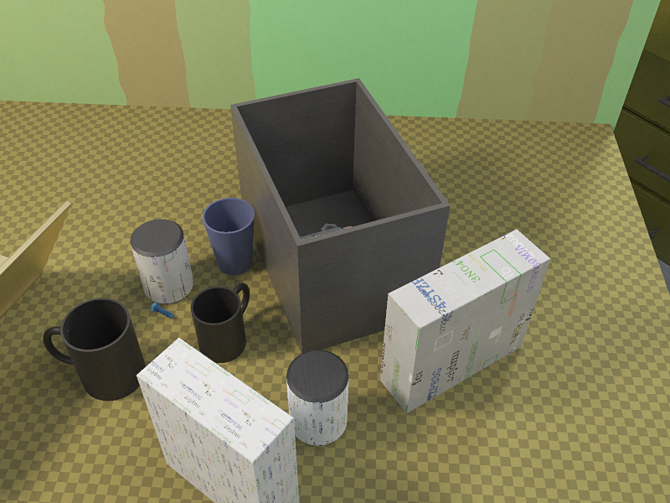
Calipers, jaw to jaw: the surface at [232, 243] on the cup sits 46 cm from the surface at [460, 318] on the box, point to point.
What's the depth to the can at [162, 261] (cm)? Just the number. 125.3
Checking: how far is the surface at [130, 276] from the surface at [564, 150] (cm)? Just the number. 100.8
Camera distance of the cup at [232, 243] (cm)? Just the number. 131.2
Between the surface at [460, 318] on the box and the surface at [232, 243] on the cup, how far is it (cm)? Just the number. 46
